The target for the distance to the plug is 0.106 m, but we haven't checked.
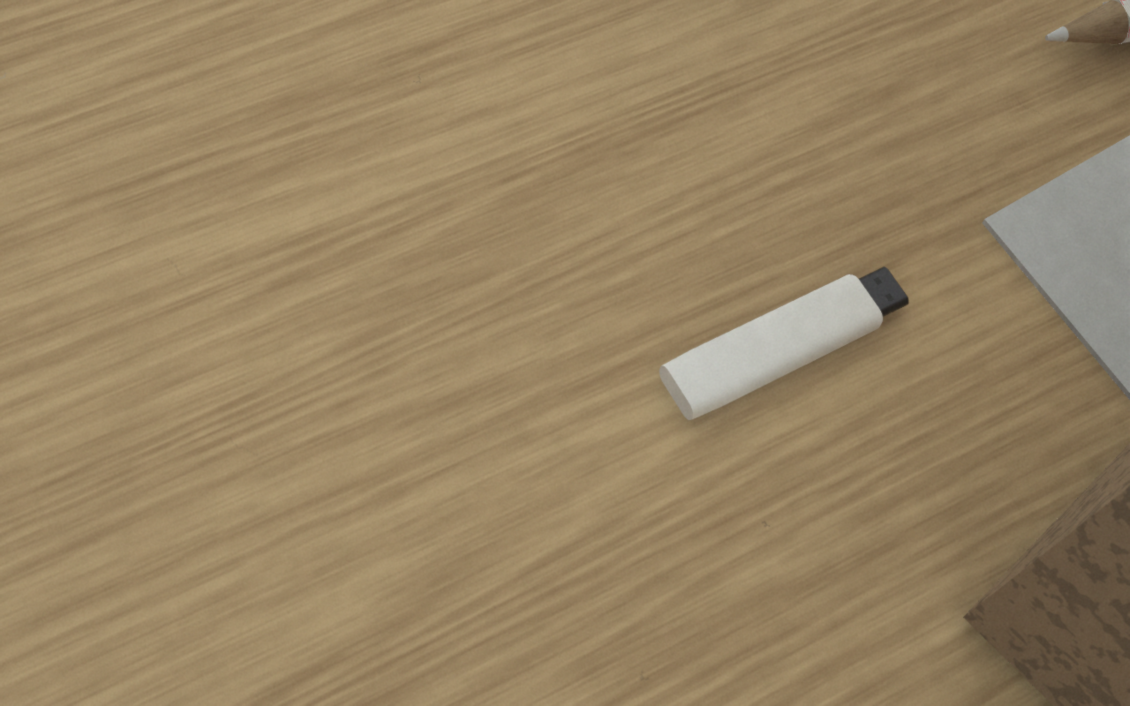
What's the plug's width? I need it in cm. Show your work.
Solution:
Distance ~ 27.1 cm
Opposite edges: (771, 312), (799, 367)
Size in pixels = sqrt((799 - 771)**2 + (367 - 312)**2) = 62 px
Focal length ~ 1580 px
Actual size = distance * size in pixels / focal length = 27.1 * 62 / 1580 = 1.1 cm
